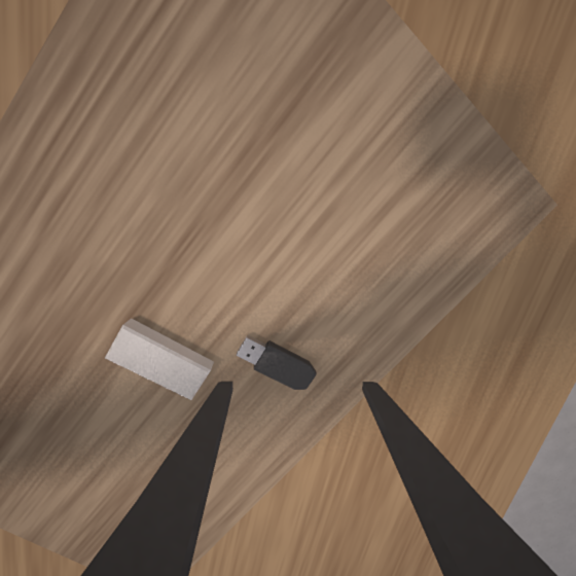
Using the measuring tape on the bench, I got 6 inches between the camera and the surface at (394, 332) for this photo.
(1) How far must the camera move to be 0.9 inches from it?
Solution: 5.1 inches
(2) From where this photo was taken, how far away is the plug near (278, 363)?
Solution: 5.7 inches
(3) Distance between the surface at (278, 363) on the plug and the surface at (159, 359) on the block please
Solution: 2.2 inches
